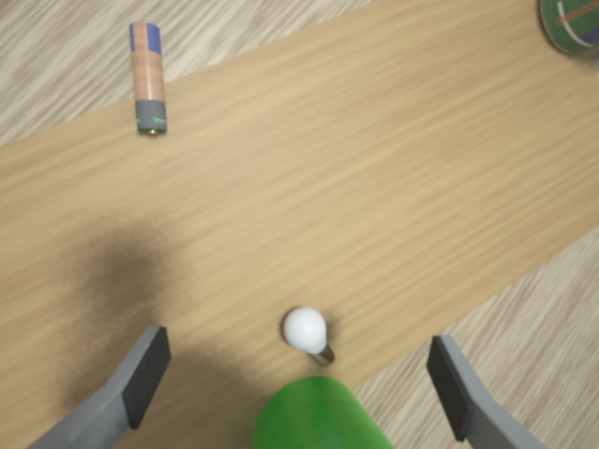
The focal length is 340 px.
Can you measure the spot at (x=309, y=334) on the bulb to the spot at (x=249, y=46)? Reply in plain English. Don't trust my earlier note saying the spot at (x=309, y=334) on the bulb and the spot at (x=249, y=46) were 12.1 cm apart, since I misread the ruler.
It's about 16.5 cm.
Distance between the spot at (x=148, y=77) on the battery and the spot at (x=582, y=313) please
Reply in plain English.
I get 36.5 cm.
